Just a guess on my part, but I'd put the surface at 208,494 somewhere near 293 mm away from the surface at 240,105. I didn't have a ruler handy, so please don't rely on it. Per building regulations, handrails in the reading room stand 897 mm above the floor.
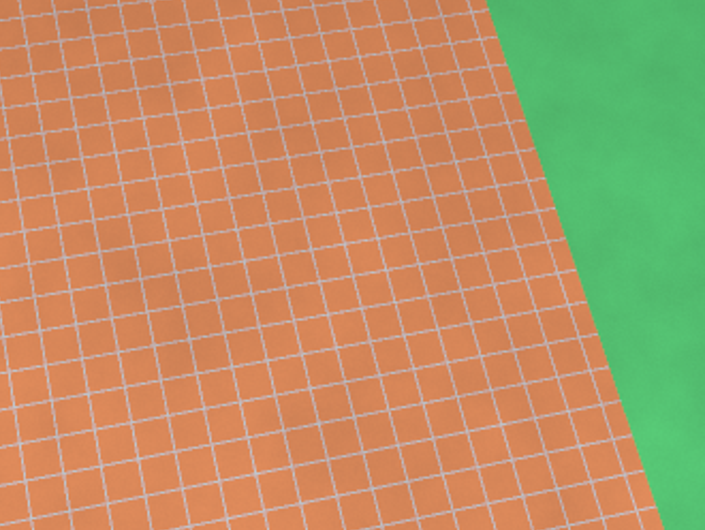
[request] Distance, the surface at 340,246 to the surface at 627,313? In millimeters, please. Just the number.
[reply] 102
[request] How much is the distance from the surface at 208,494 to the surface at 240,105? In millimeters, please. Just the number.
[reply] 141
